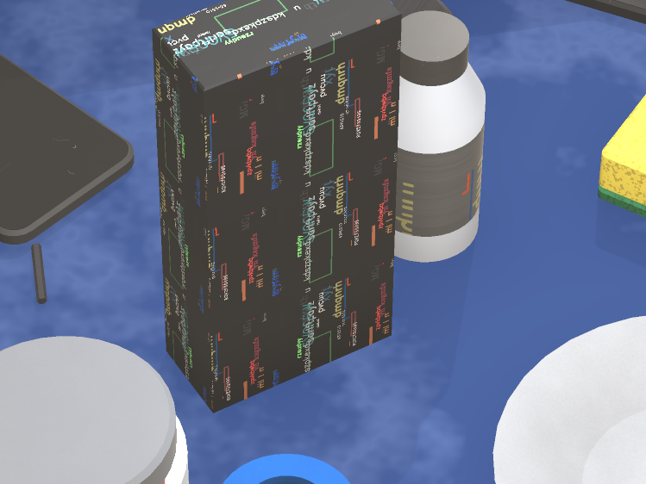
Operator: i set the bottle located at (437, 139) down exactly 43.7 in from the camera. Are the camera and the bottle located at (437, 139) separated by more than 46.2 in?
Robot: No
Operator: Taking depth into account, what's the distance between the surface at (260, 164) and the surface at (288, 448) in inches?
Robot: 4.6
